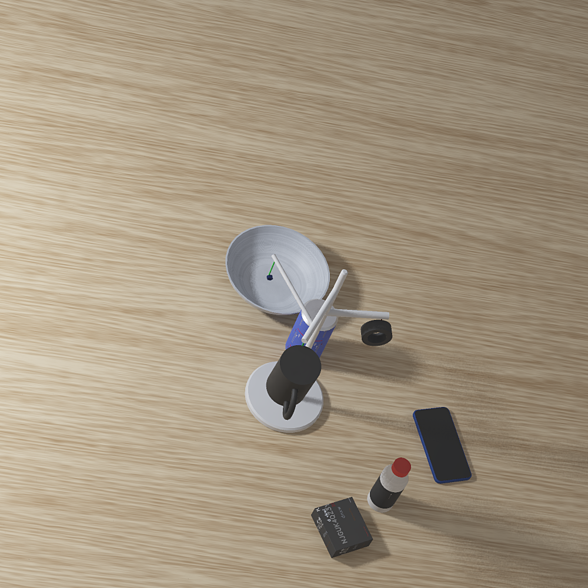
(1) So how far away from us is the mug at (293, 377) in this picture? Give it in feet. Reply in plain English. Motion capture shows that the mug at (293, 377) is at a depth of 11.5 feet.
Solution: From what you told me, 11.5 feet.
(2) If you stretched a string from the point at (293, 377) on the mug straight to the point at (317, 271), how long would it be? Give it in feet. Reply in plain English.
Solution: I get 2.4 feet.
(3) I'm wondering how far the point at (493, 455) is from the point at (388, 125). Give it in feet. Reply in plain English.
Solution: I get 3.4 feet.
